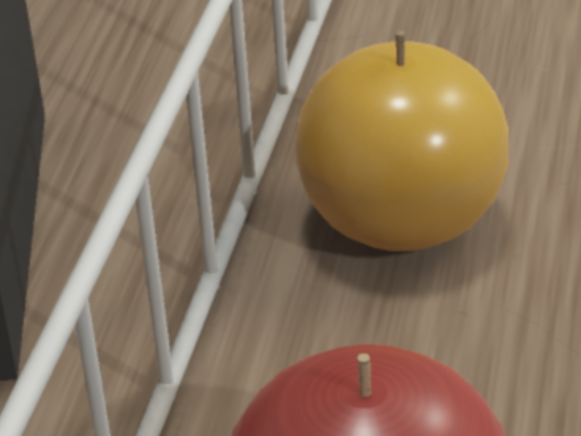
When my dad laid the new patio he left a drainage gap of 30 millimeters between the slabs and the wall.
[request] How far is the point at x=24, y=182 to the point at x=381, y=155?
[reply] 110 millimeters
